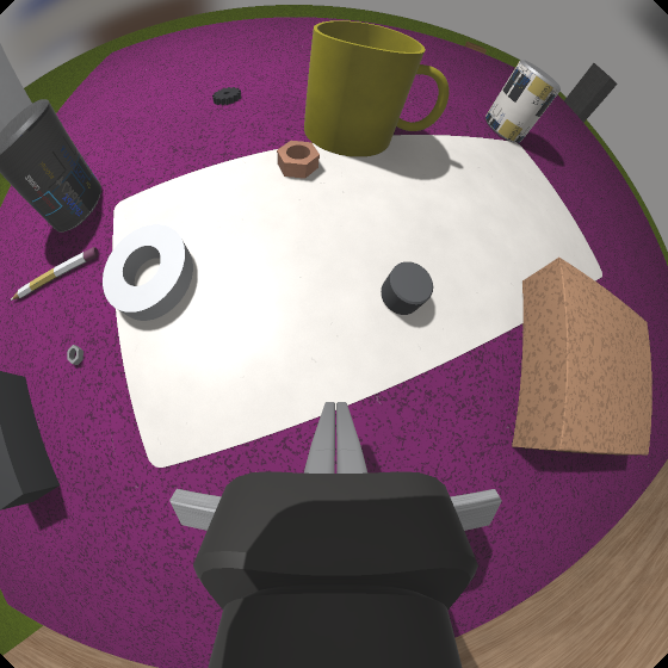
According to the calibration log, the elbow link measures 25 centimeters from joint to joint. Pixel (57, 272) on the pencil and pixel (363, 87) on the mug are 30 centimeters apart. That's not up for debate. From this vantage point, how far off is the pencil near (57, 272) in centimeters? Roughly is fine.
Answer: 17
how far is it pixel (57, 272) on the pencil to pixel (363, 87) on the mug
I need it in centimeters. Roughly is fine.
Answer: 30
